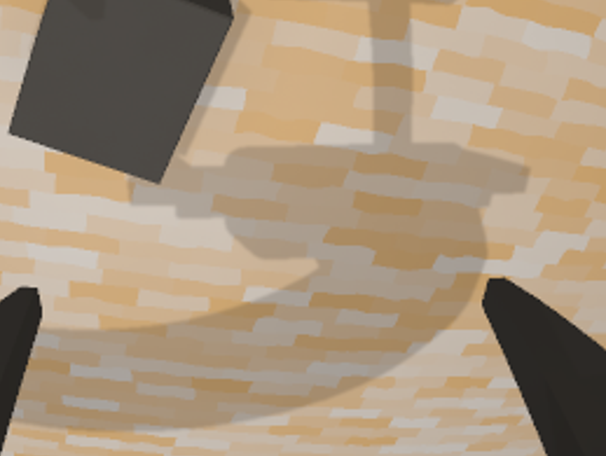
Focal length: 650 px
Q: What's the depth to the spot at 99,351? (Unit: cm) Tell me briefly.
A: Roughly 31.8 cm.
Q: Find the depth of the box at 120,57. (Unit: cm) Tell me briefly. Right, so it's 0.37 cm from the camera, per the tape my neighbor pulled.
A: Roughly 18.9 cm. The 0.37 cm figure must have the wrong number or unit.
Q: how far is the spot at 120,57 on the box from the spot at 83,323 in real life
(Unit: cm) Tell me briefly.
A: It comes to 16.2 cm.
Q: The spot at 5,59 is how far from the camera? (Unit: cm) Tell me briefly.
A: That's 21.8 cm.
